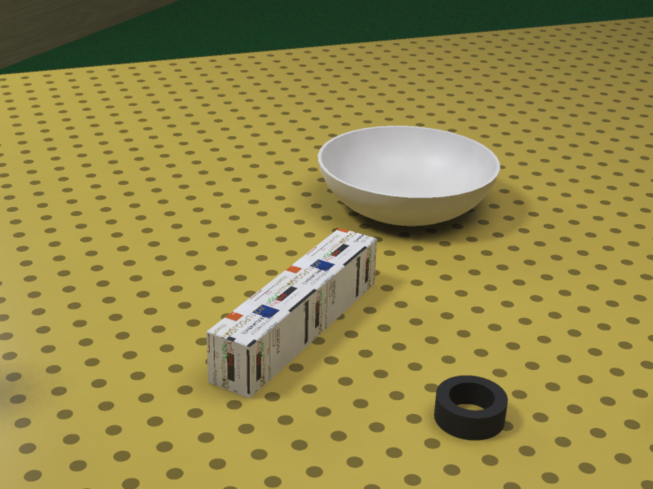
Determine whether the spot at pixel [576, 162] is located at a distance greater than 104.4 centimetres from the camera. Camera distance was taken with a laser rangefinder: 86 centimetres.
No
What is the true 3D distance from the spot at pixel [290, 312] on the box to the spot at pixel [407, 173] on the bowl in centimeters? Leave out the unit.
27.4
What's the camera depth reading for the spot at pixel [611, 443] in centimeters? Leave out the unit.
52.6
